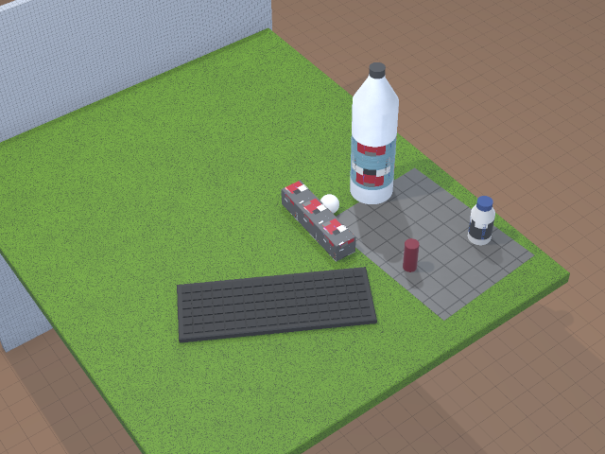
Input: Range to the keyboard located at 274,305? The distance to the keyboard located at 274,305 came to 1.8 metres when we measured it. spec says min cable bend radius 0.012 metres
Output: 1.8 metres.
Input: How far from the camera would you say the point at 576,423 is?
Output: 2.4 metres.
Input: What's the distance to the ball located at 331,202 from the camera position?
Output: 2 metres.
